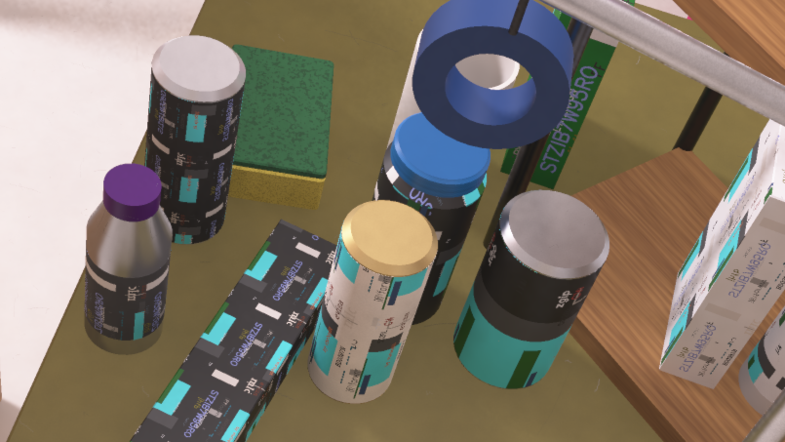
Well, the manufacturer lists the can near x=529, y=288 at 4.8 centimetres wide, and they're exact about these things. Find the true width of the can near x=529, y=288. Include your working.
True size: about 4.8 cm (given)
So the width is 4.8 cm.
